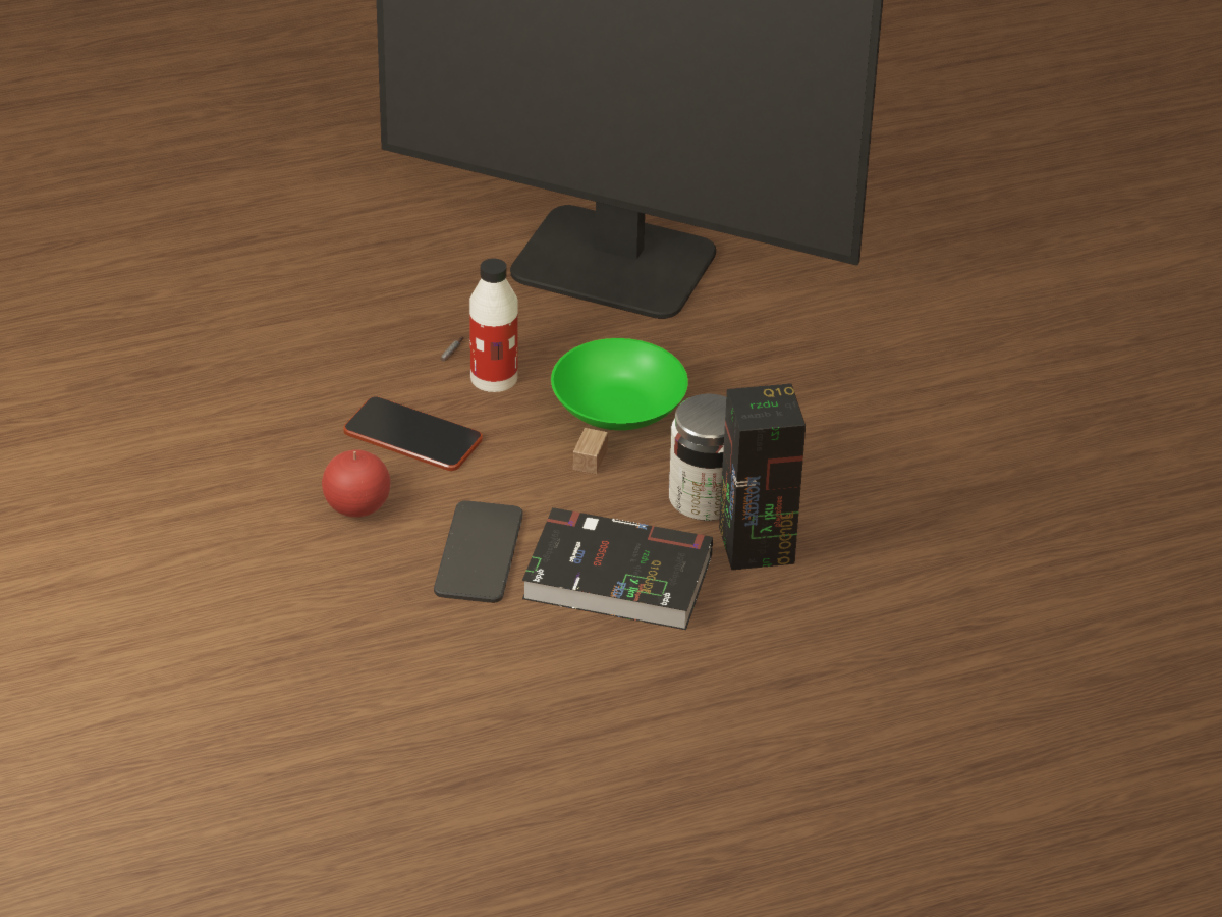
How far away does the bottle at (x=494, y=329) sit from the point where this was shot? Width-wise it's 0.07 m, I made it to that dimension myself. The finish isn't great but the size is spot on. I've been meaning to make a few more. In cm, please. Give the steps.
Physical span = 7.0 cm (your figure)
Endpoints: (469, 325), (517, 325)
Apparent span = 517 - 469 = 48 px
Focal length ≈ 3020 px
Distance = focal length * physical span / apparent span = 3020 * 7.0 / 48 = 440.4 cm
